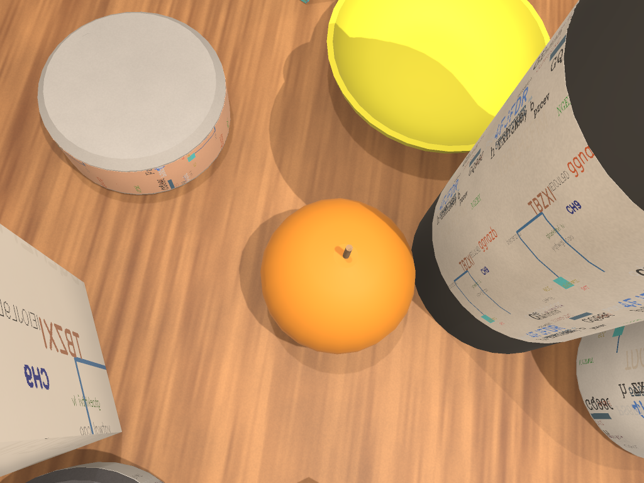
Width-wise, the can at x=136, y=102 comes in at 83 mm.
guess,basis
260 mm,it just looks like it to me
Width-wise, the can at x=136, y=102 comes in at 83 mm.
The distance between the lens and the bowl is 306 mm.
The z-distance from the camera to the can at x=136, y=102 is 251 mm.
